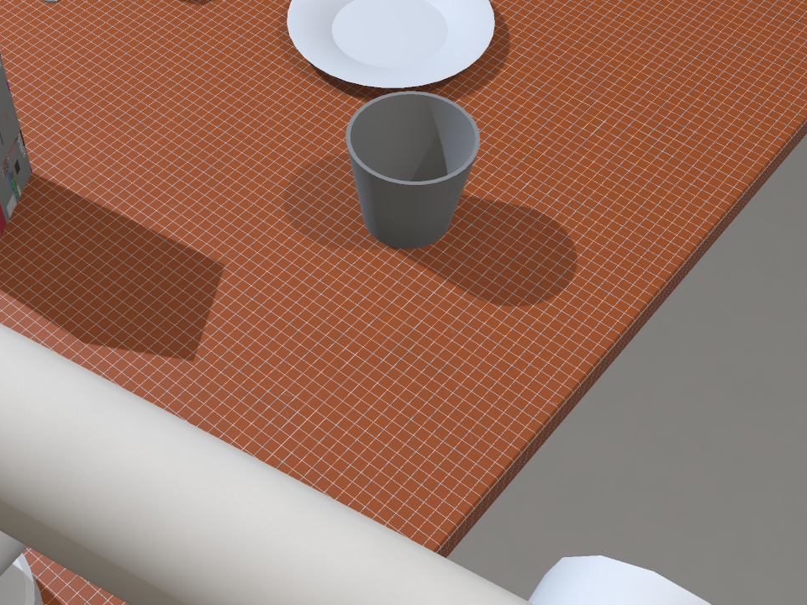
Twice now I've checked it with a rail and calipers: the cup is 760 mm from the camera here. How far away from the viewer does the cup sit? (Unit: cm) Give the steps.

Depth ≈ 76.0 cm (as stated)
No estimate is needed, so the answer is 76.0 cm.
